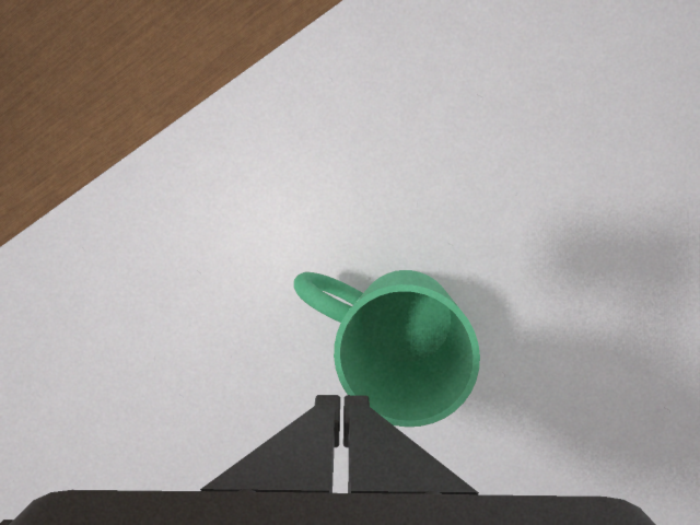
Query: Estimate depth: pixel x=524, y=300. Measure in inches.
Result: roughly 9.4 in
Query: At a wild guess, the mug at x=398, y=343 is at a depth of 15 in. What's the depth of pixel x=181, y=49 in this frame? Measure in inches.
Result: roughly 49.3 in
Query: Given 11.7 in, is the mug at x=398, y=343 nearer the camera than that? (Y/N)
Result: Y
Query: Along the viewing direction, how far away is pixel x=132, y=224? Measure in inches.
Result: roughly 11 in
